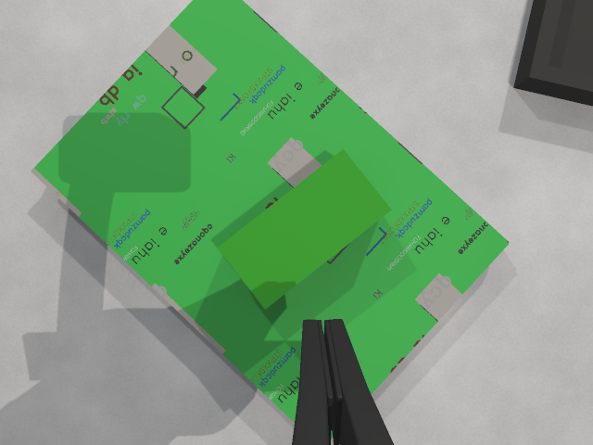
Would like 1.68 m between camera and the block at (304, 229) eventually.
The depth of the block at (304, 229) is 0.14 m.
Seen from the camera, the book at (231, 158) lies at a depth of 0.16 m.
